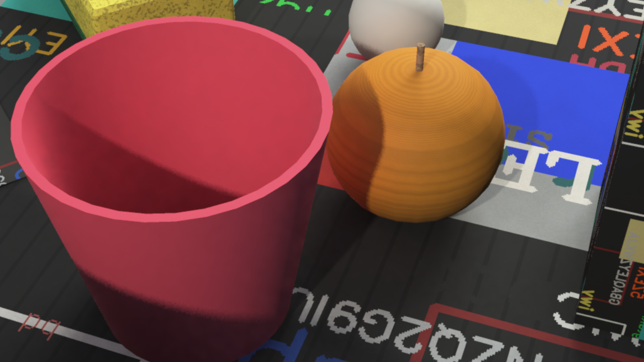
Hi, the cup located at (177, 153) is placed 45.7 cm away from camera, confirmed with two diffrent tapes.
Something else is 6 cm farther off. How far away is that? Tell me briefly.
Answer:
Going by the figure you gave, it's 51.7 cm.
